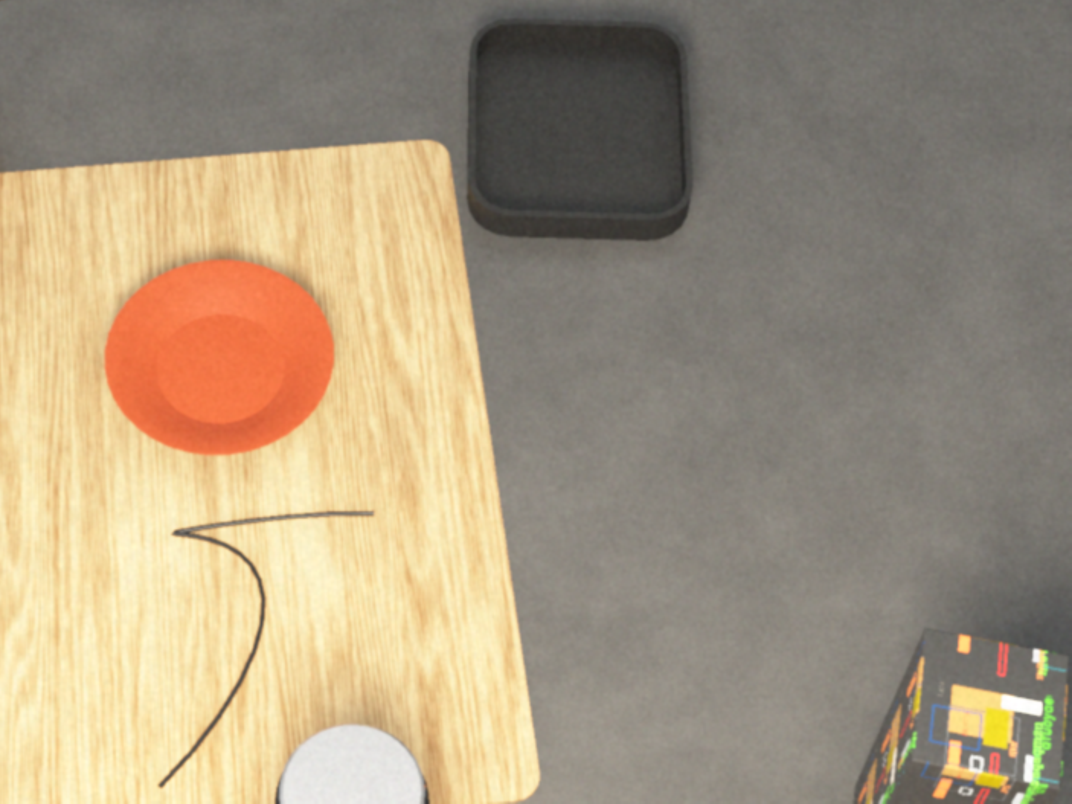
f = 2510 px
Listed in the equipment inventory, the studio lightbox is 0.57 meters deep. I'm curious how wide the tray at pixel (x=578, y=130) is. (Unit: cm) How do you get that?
Depth ≈ 171.0 cm
Edges: (469, 127), (690, 131)
Size in the image = √((690 − 469)² + (131 − 127)²) = 221 px
Physical size = depth × size in the image / focal length = 171.0 × 221 / 2510 = 15.1 cm
